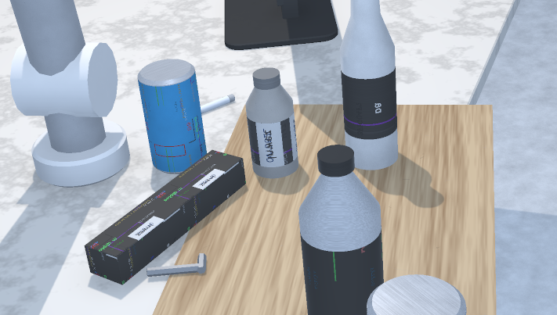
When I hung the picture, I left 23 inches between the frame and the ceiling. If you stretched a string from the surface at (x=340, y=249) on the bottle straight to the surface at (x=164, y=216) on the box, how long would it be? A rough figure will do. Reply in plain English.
Straight line: 10 inches.

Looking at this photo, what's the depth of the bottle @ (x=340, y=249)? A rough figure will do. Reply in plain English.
It's 32 inches away.

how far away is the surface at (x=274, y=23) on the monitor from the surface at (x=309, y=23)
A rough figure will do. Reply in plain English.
It's about 2 inches.

